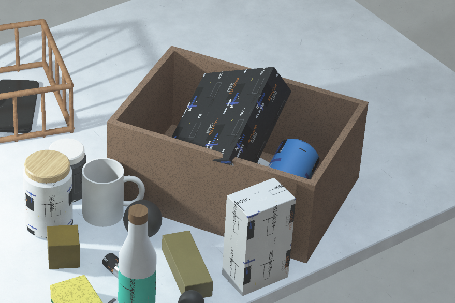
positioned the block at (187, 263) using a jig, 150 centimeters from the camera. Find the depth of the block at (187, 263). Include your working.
Depth = 150.0 cm (from the question)
So the depth is 150.0 cm.
